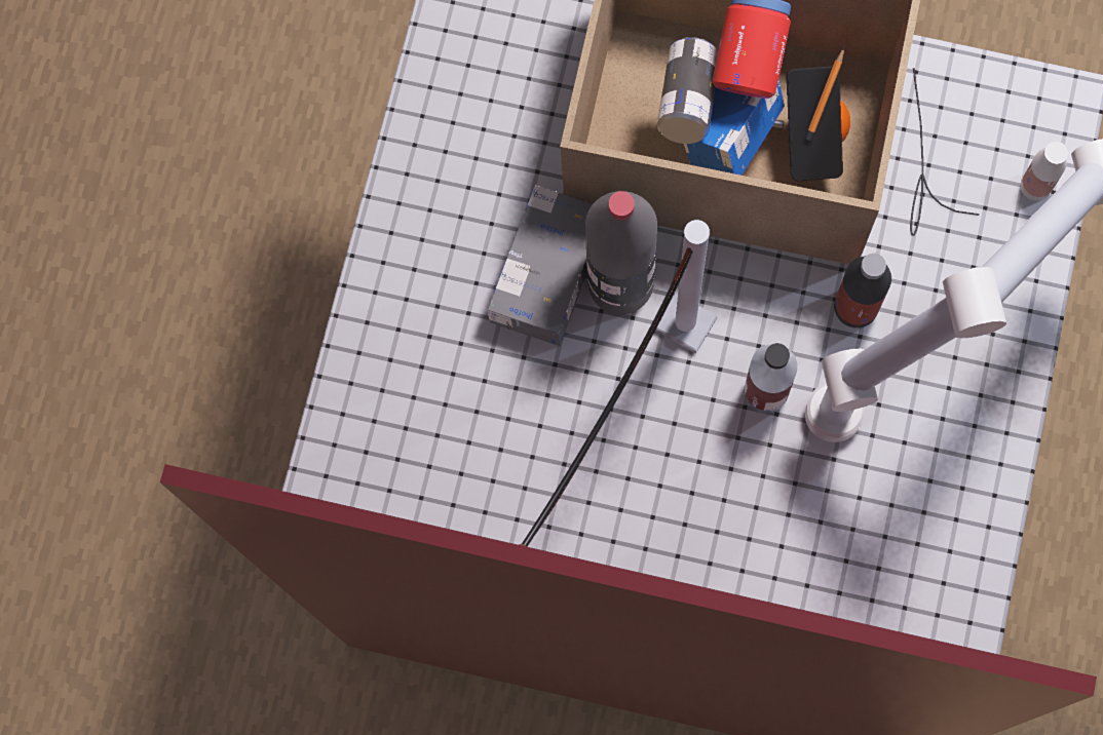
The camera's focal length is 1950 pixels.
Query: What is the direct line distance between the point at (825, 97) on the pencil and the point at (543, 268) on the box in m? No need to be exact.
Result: 0.4 m.
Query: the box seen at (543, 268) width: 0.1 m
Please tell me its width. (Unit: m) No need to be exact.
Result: 0.1 m.
